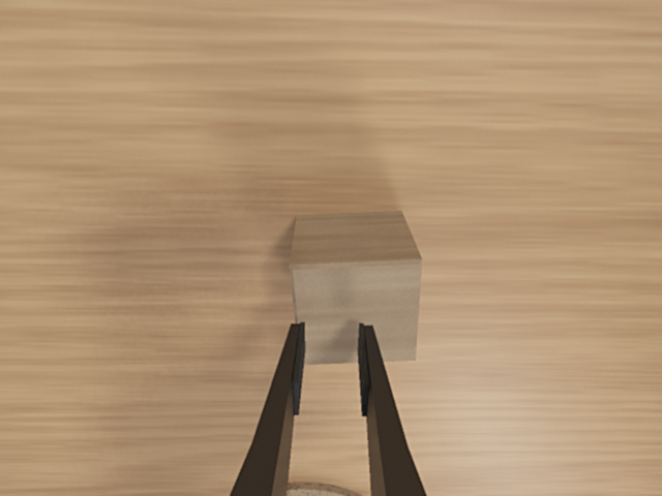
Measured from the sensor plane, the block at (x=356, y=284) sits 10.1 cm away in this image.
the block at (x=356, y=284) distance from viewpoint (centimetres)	10.1
